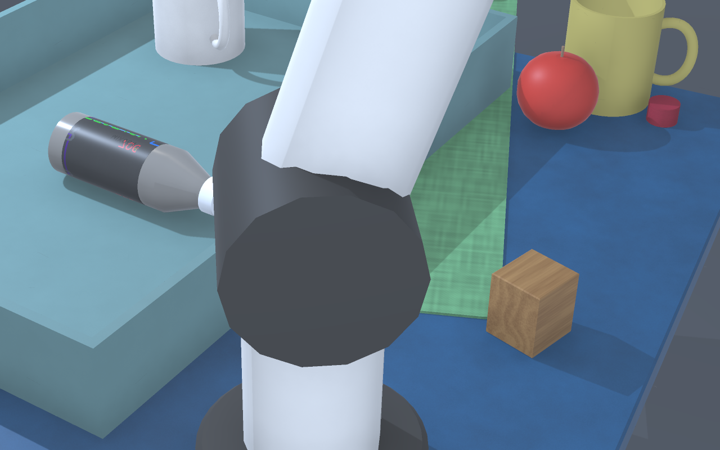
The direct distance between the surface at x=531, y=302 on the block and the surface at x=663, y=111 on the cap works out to 38 centimeters.
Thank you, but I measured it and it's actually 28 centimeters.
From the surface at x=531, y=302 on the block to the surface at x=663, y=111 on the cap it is 28 centimeters.
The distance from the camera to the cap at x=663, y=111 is 90 centimeters.
